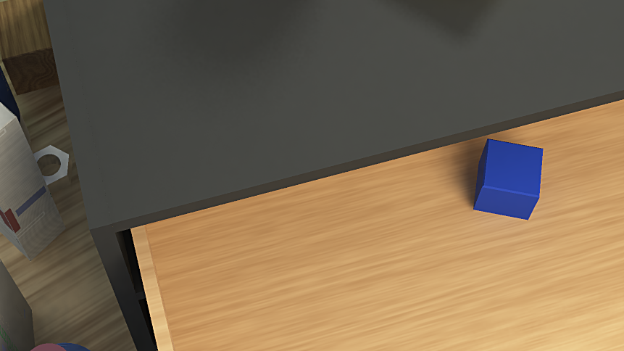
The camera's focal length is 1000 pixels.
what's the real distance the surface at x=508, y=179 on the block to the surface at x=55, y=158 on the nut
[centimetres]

37.5 cm

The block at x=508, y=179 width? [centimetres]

3.9 cm

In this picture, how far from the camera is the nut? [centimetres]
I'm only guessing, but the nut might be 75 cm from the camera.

82.1 cm

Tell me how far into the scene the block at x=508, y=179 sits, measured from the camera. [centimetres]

63.6 cm

